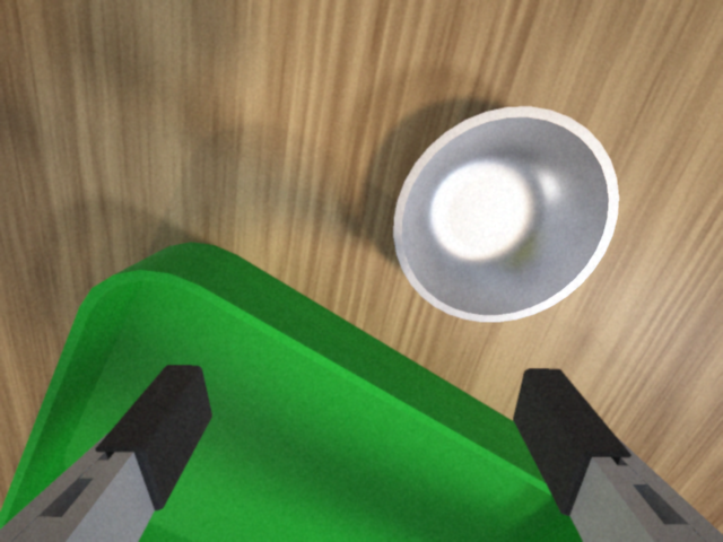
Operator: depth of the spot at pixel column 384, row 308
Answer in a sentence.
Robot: The spot at pixel column 384, row 308 is at a depth of 166 mm.
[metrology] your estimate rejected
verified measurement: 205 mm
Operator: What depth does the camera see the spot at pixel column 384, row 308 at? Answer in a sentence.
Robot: Seen from the camera, the spot at pixel column 384, row 308 lies at a depth of 205 mm.
